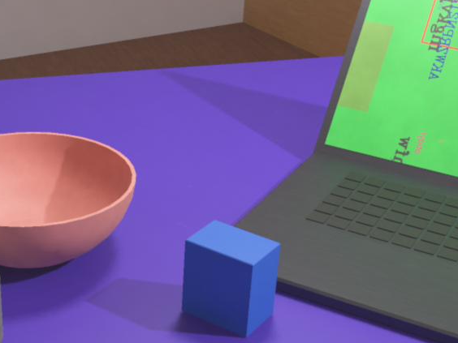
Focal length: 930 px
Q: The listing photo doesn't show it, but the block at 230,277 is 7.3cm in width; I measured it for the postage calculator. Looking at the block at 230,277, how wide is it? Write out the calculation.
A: True size = 7.3 cm (as stated)
There's nothing to calculate: the width is 7.3 cm.
